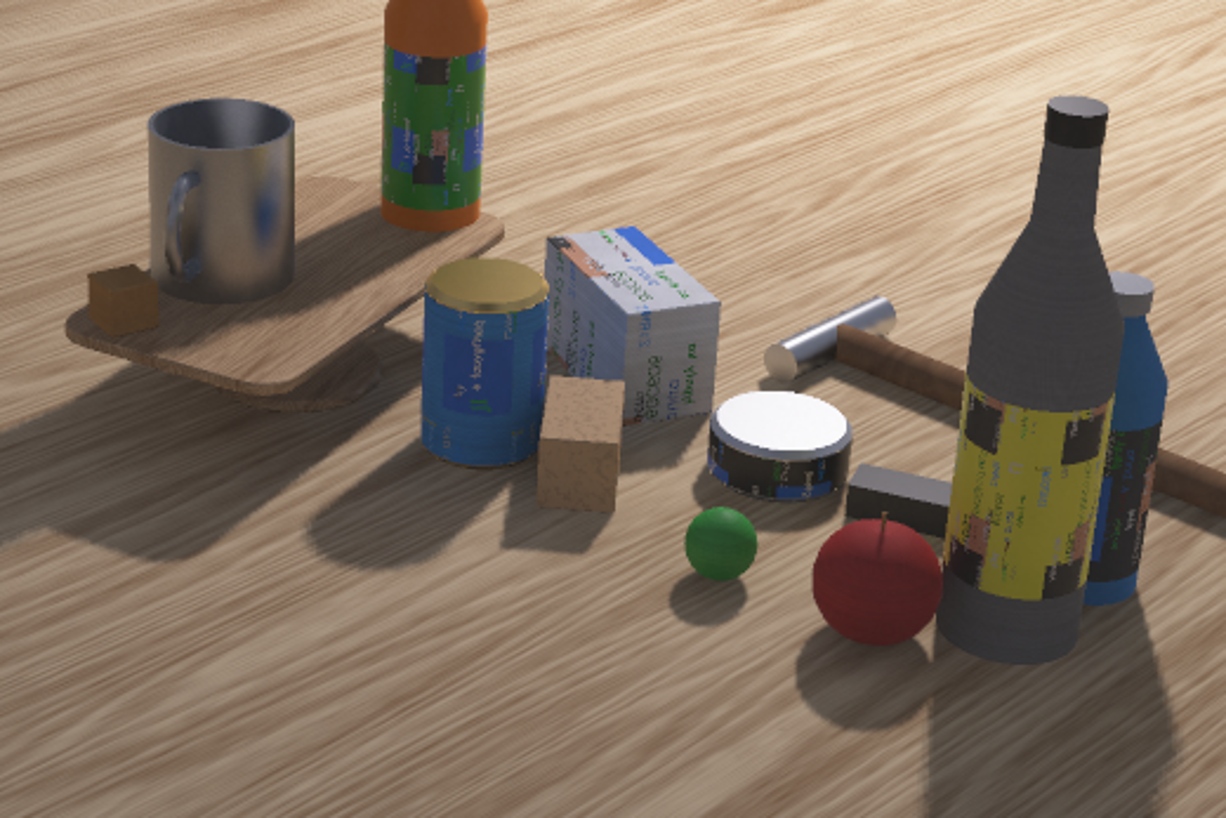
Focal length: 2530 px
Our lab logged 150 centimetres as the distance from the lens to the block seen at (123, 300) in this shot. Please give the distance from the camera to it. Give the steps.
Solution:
Distance: about 150.0 cm (given)
There's nothing to calculate: the depth is 150.0 cm.
